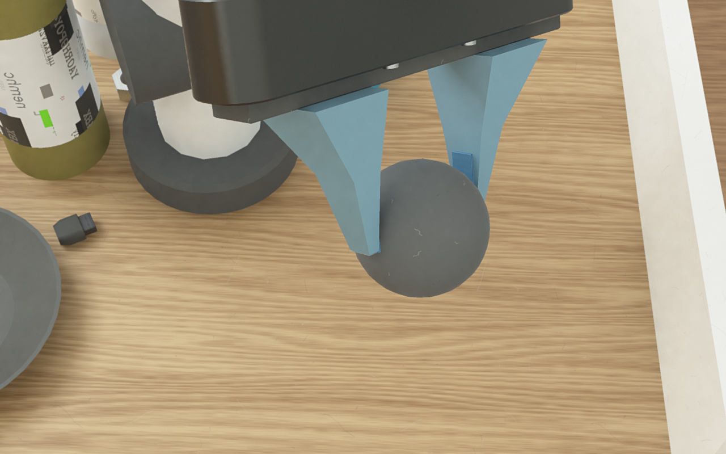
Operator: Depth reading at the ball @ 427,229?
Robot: 327 millimeters
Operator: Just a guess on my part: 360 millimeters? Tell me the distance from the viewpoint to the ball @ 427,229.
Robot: 327 millimeters
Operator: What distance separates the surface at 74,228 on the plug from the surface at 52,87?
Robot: 103 millimeters
